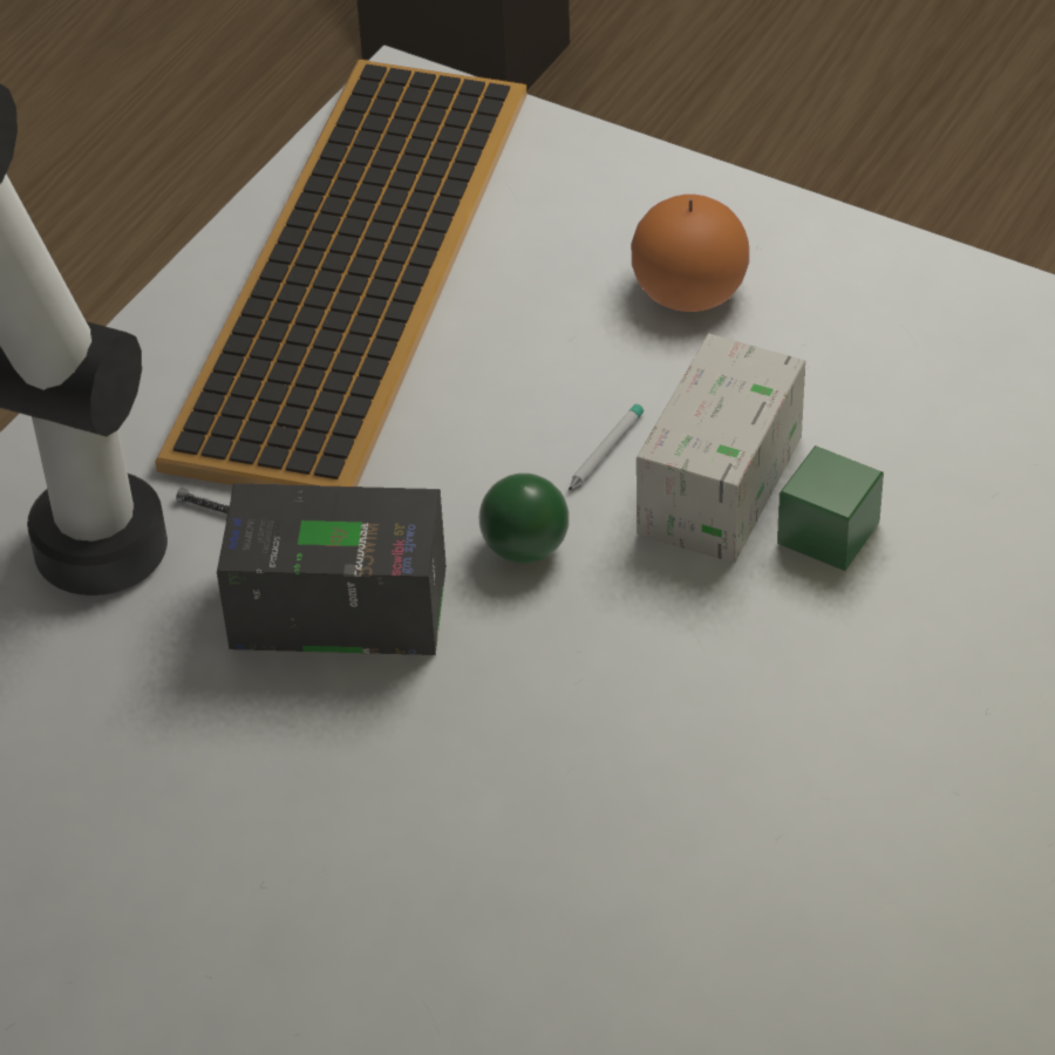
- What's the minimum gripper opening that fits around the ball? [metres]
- Around 0.06 metres, I'd say.
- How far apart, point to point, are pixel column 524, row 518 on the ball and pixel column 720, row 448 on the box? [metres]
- My estimate is 0.13 metres.
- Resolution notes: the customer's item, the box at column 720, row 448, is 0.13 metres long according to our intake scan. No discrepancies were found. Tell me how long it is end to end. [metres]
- It's 0.13 metres long.
